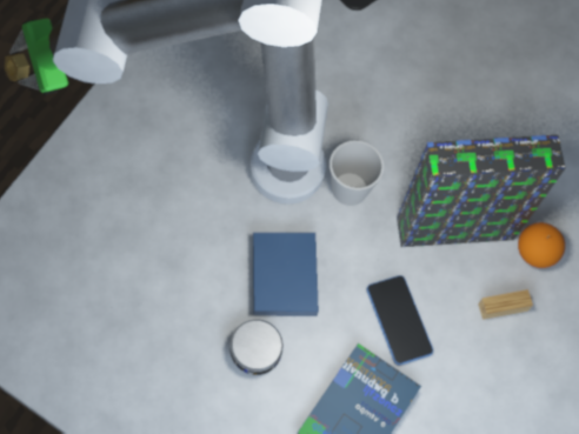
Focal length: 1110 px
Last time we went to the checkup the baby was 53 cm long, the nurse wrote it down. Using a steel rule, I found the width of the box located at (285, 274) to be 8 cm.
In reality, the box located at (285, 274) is 8 cm wide.
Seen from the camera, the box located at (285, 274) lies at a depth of 139 cm.
